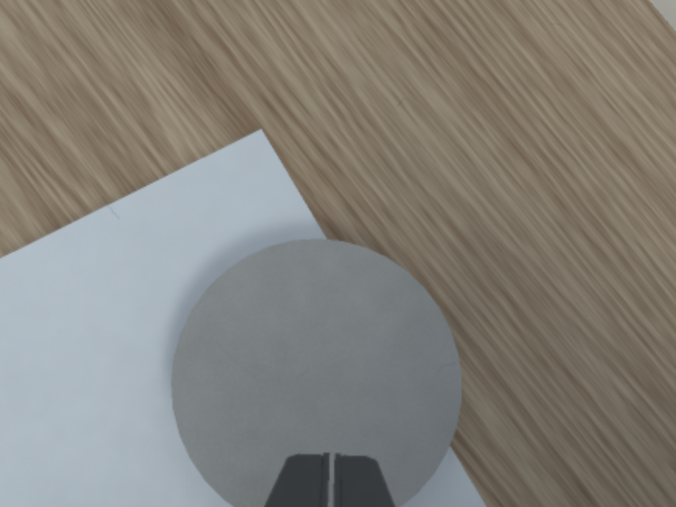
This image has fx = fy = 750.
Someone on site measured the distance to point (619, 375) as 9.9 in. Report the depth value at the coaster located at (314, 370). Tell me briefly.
The depth is 9.2 in.
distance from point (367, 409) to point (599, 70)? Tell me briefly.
It comes to 6 in.
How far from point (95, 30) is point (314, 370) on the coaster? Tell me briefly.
It comes to 5.4 in.
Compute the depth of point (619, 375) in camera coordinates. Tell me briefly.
Based on your figure, 9.9 in.
